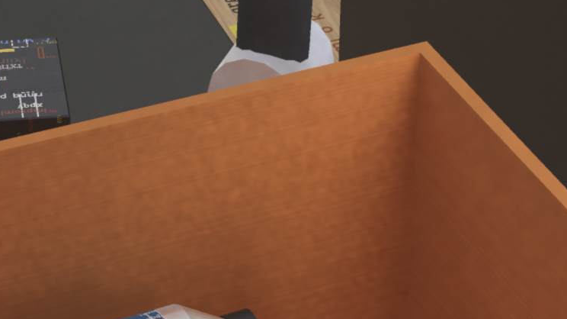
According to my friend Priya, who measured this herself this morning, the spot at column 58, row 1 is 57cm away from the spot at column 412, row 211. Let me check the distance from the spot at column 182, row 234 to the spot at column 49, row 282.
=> Straight line: 9cm.
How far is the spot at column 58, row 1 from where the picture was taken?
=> Depth: 264cm.
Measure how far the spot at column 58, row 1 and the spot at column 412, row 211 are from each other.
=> 57cm
